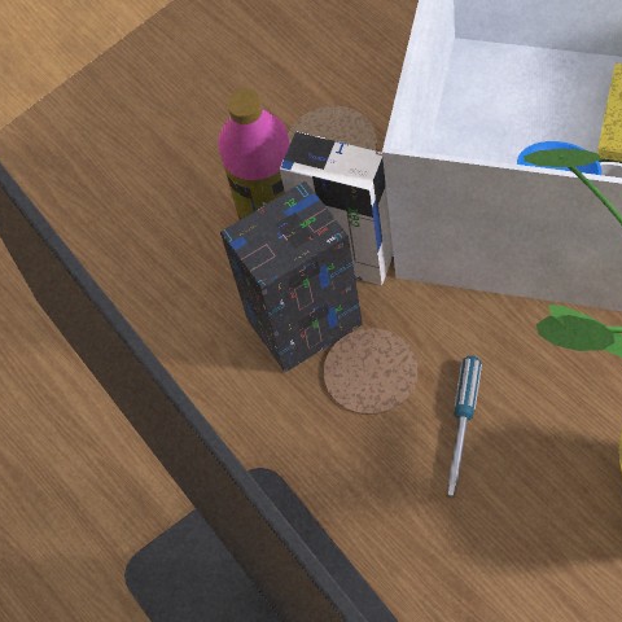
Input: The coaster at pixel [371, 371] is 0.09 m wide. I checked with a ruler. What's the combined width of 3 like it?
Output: 0.27 m
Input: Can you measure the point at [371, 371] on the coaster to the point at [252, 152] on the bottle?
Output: ~0.24 m
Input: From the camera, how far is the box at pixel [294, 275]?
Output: ~1.3 m
